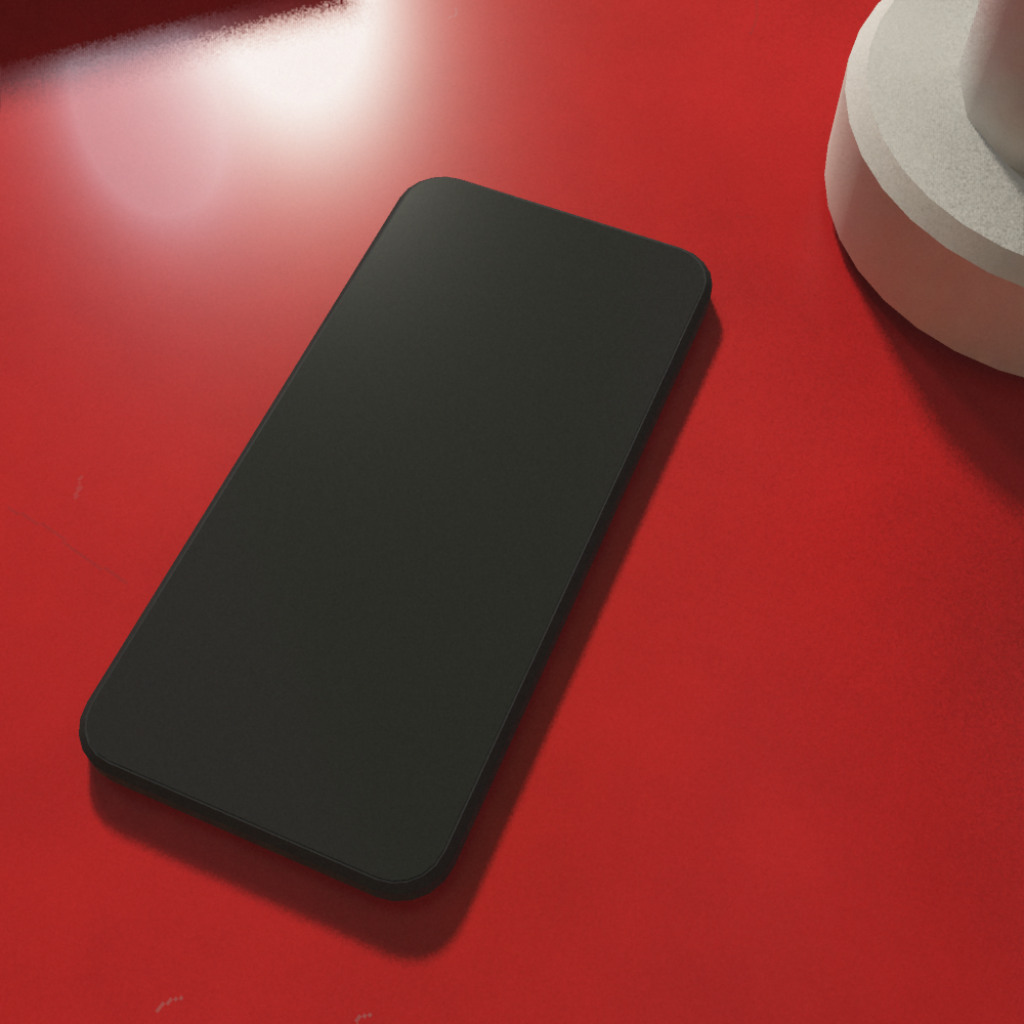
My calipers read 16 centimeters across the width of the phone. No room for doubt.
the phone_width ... 16 centimeters
